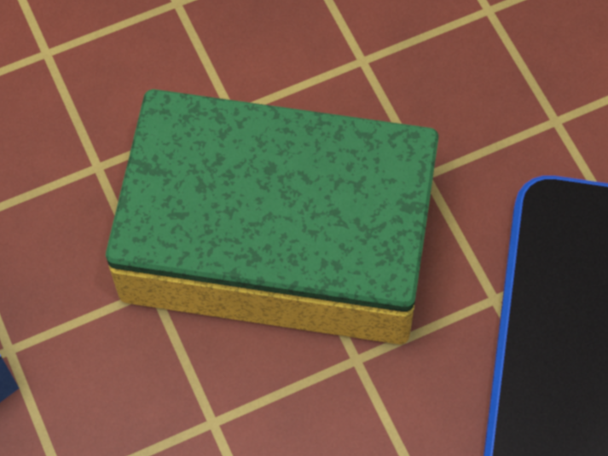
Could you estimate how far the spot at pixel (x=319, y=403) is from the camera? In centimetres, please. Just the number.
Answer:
42
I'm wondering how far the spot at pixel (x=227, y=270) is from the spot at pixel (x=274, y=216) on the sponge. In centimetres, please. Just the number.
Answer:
2.1
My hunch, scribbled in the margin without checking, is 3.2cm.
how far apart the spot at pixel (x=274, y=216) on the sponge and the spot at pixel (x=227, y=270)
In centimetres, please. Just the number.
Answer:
2.1
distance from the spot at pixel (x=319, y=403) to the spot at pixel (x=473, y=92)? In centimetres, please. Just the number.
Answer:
11.3
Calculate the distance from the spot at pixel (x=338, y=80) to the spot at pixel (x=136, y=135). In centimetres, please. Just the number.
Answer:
7.5
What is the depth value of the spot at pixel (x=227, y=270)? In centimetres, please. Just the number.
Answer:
40.3
